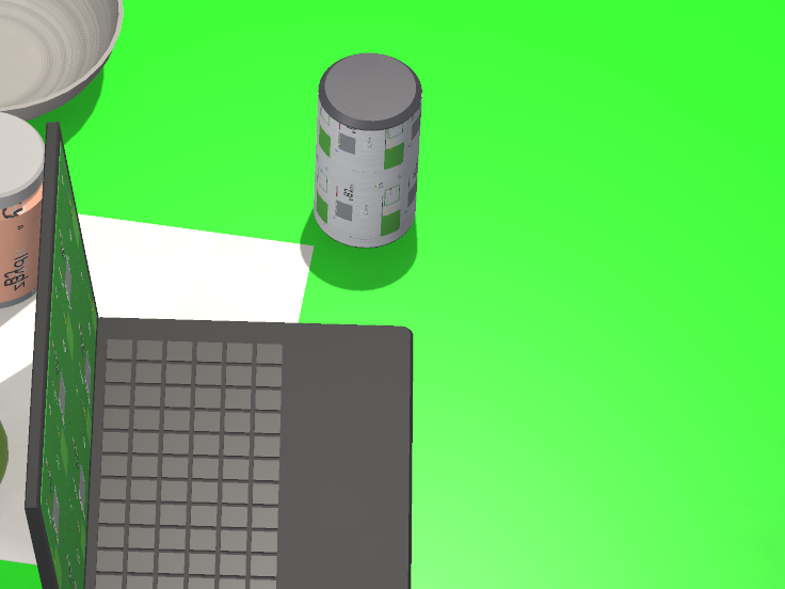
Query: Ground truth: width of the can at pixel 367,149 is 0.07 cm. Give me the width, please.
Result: It looks closer to 0.07 m, so I'd double-check that 0.07 cm.
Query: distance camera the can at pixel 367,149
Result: roughly 4.24 m
